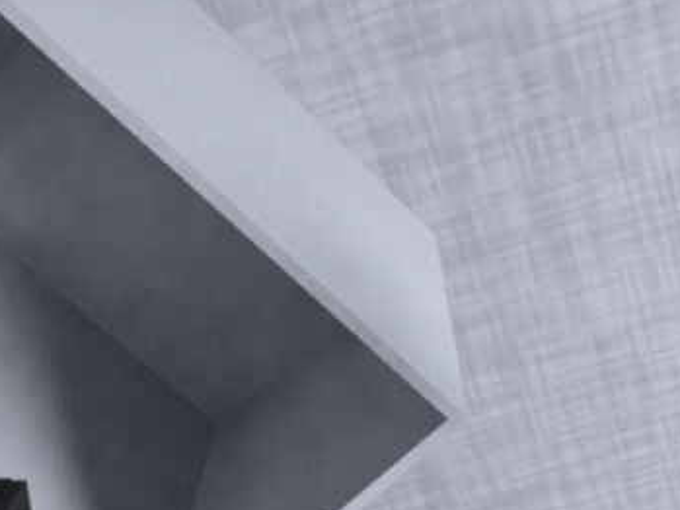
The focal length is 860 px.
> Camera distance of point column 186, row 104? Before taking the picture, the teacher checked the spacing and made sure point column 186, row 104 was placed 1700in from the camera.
It looks closer to 5.6in, so I'd double-check that 1700in.
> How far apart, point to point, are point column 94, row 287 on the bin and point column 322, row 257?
4in
